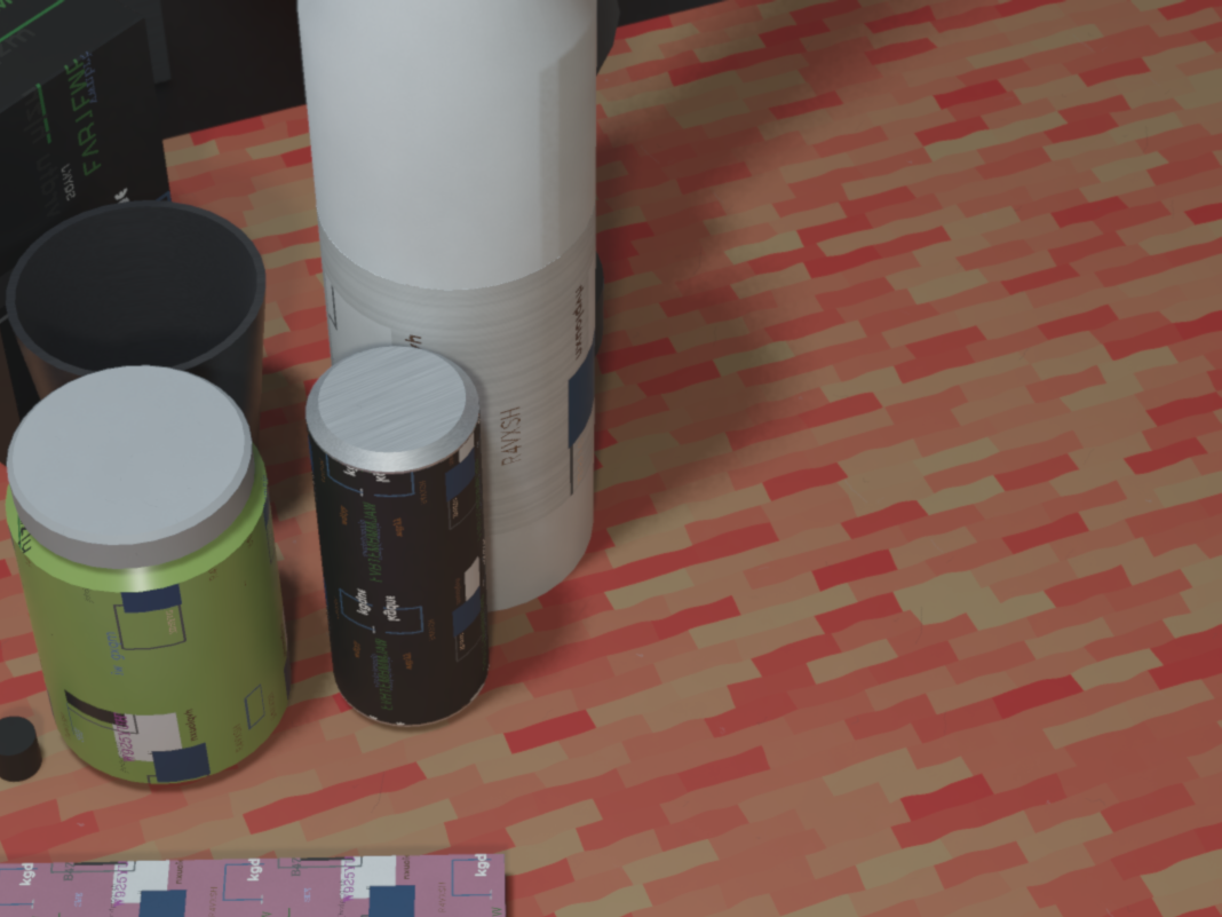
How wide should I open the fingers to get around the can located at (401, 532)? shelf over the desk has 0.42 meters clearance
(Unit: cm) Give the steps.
Depth ≈ 86.1 cm
Opposite edges: (319, 542), (483, 530)
Size in the image = sqrt((483 - 319)^2 + (542 - 530)^2) = 164 px
Focal length ≈ 2740 px
Physical size = depth * size in the image / focal length = 86.1 * 164 / 2740 = 5.2 cm
